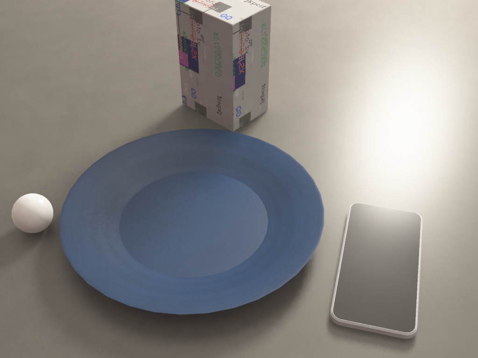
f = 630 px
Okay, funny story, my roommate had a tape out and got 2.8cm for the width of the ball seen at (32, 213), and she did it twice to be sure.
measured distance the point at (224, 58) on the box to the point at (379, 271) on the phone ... 21.1cm.
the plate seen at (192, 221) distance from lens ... 46.6cm.
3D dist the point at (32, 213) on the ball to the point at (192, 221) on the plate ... 11.4cm.
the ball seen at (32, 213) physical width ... 2.8cm.
